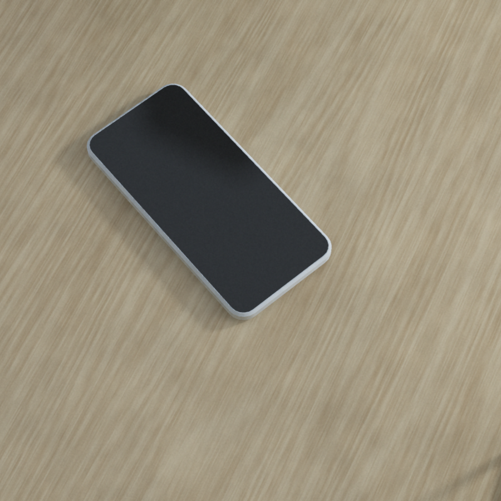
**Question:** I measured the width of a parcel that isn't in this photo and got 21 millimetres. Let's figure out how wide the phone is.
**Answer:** Close to 76 millimetres.

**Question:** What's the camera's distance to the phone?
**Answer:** About 804 millimetres.

